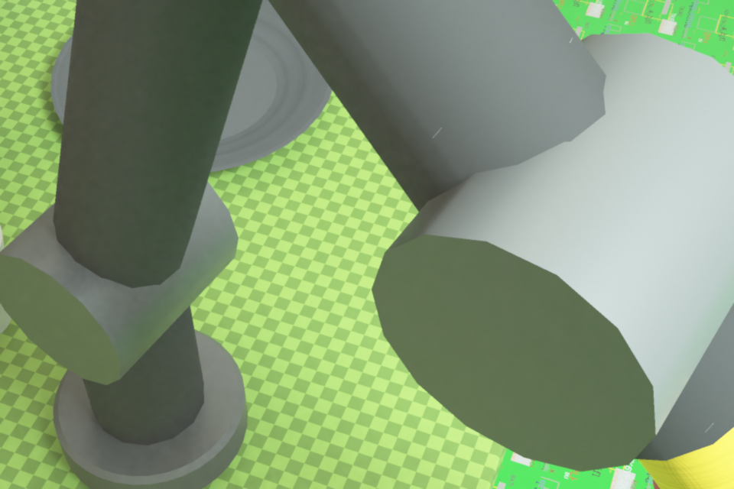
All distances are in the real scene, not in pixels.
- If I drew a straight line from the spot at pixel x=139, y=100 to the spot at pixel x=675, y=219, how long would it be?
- 25.3 cm
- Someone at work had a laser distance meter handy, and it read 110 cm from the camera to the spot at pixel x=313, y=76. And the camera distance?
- 110 cm
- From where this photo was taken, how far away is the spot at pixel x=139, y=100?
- 53.6 cm
